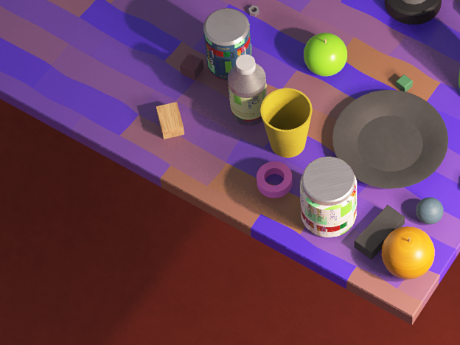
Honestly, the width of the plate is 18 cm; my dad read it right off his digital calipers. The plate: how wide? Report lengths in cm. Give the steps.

Real span = 18.0 cm (as stated)
No estimate is needed, so the answer is 18.0 cm.
